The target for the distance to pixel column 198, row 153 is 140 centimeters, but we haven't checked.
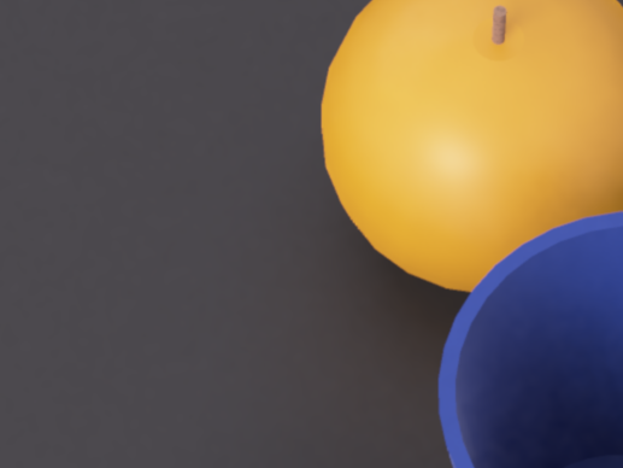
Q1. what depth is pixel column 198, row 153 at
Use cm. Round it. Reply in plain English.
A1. Estimated at 78 centimeters.

